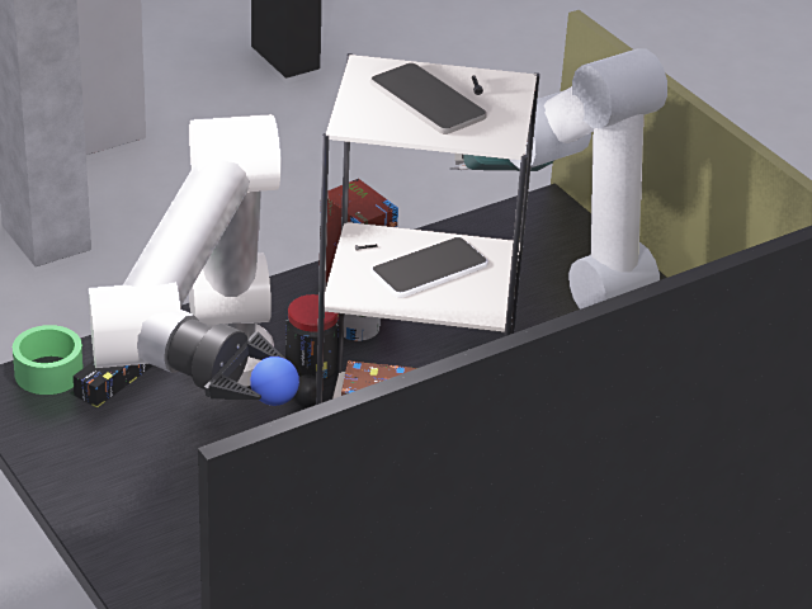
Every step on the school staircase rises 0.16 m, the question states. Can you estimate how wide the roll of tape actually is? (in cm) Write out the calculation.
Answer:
Depth ≈ 279.0 cm
Opposite edges: (13, 359), (81, 359)
Size in pixels = 81 − 13 = 68 px
Focal length ≈ 2030 px
Actual size = depth × size in pixels ÷ focal length = 279.0 × 68 ÷ 2030 = 9.3 cm
